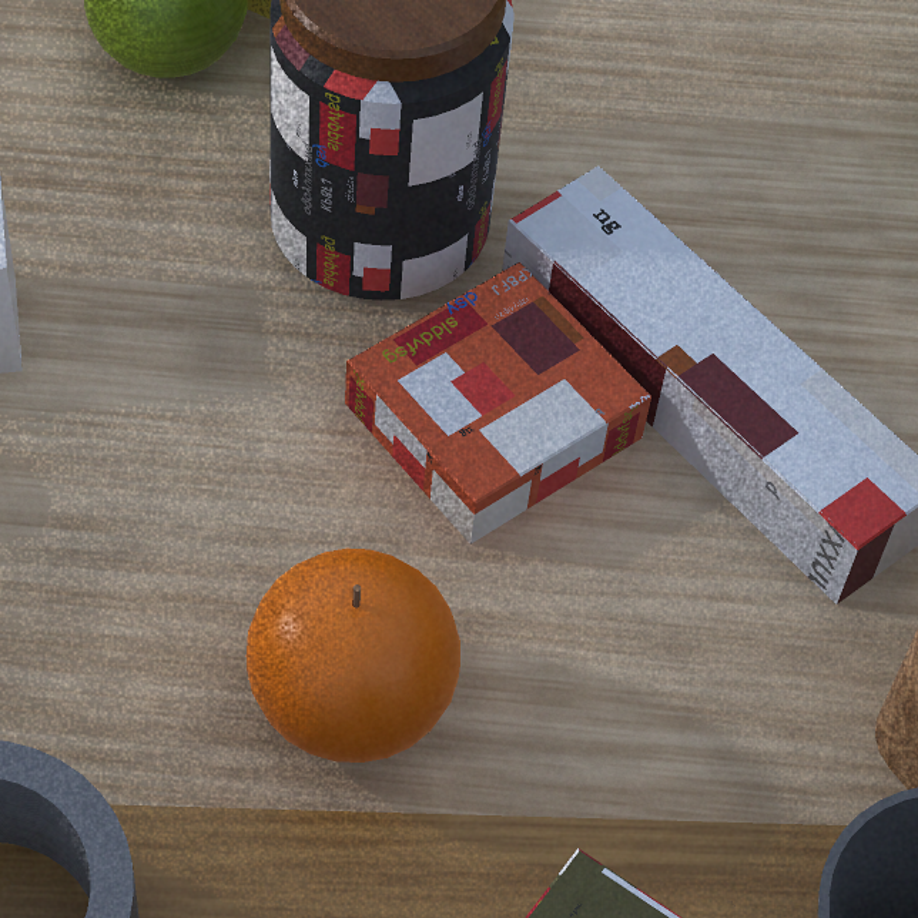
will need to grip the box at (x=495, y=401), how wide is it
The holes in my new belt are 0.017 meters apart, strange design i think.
0.084 meters
